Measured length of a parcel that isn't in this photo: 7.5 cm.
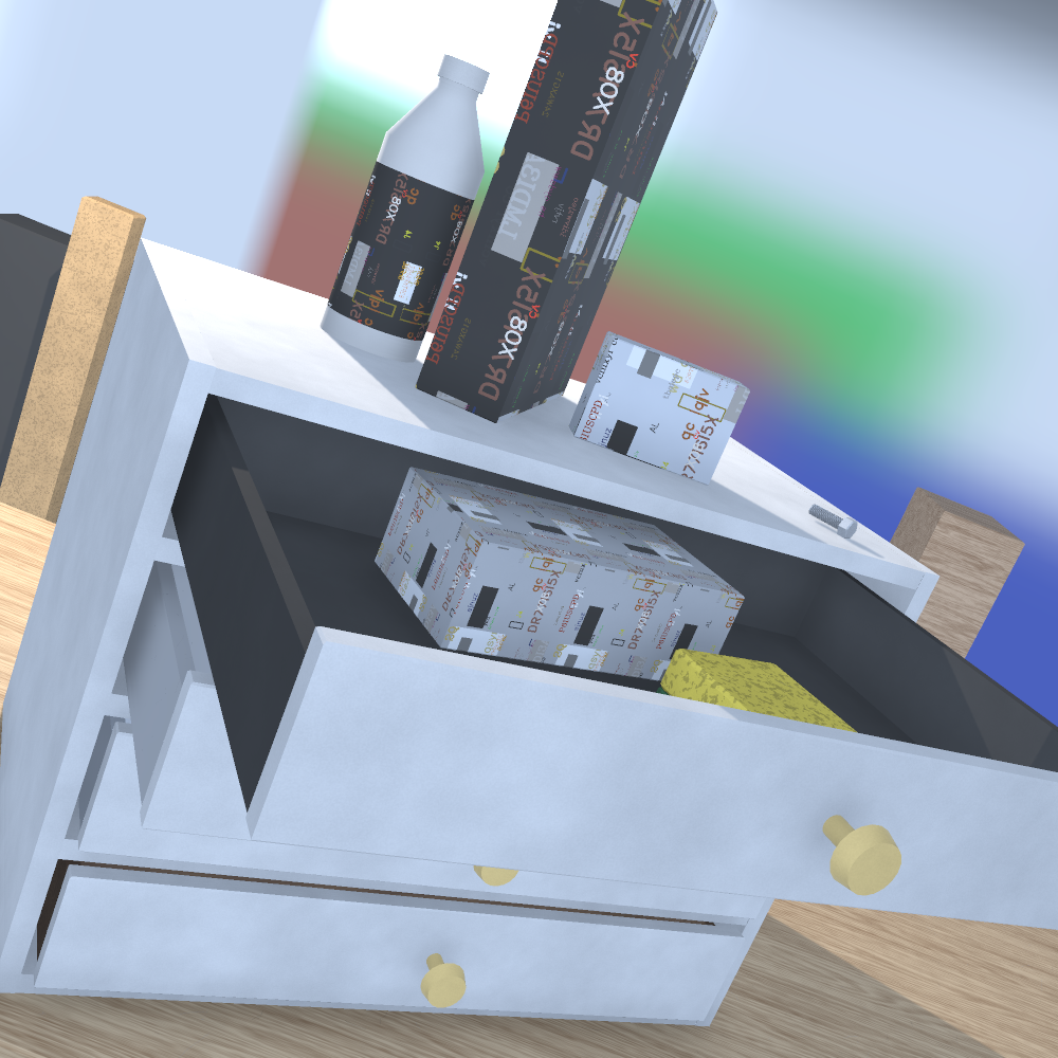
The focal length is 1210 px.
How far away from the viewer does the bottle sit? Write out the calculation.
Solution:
True size: about 18.3 cm
Edge pixels: (366, 350), (466, 62)
Size in pixels = sqrt((466 - 366)^2 + (350 - 62)^2) = 305 px
Distance = focal length * true size / size in pixels = 1210 * 18.3 / 305 = 72.6 cm
